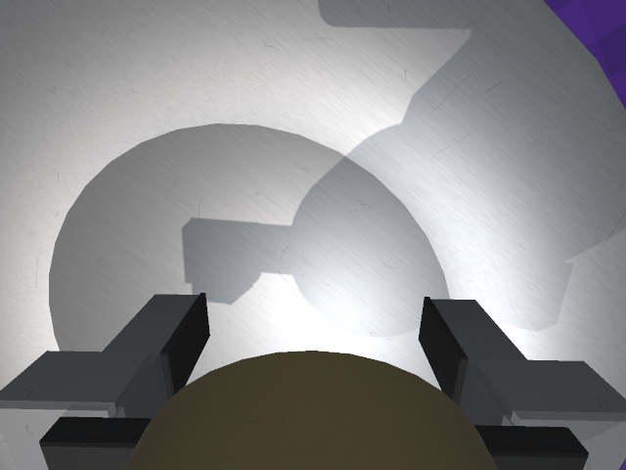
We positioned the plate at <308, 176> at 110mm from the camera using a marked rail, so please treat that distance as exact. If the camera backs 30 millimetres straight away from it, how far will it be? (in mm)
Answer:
It works out to 140 millimetres.
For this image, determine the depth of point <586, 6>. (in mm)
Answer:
94 millimetres.
